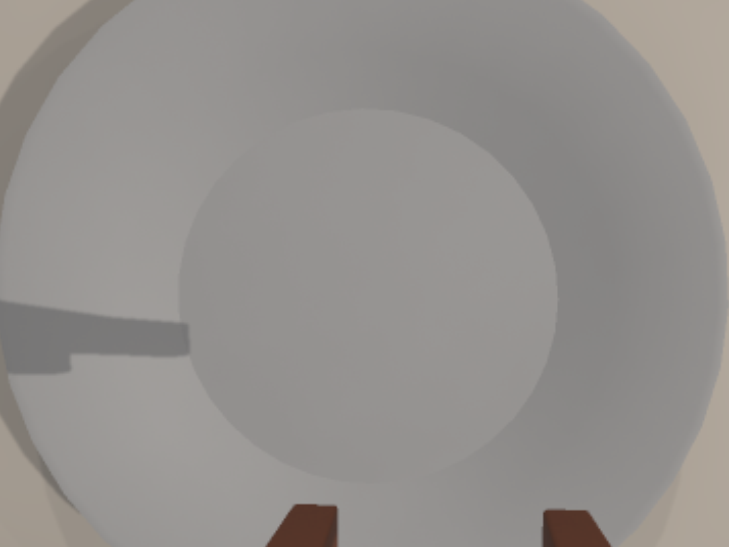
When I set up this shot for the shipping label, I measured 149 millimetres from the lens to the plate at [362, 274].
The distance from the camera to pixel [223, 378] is 155 millimetres.
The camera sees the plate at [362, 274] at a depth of 149 millimetres.
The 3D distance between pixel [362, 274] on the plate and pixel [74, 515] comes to 95 millimetres.
